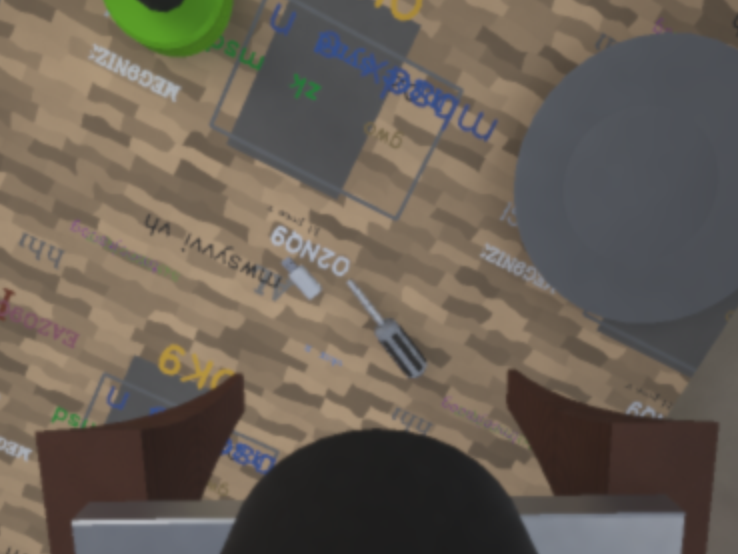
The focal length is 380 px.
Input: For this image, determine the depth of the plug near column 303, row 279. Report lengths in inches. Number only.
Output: 12
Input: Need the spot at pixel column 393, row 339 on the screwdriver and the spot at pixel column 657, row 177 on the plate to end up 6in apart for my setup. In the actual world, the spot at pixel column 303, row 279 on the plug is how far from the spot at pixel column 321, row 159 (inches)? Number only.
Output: 4
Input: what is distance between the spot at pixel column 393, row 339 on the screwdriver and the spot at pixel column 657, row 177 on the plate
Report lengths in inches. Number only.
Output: 10
